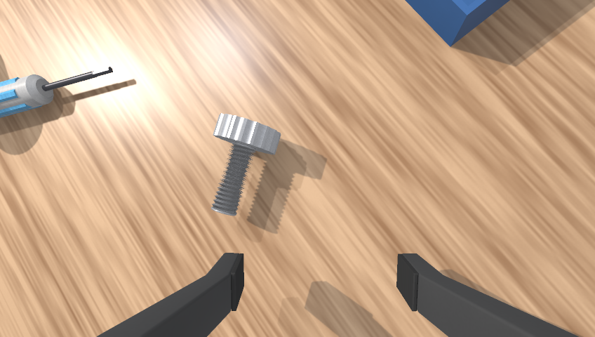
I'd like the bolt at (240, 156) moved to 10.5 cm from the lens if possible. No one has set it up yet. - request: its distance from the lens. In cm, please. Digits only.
14.6

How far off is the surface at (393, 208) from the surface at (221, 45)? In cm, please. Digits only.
11.9

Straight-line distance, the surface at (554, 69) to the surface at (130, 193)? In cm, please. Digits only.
20.7

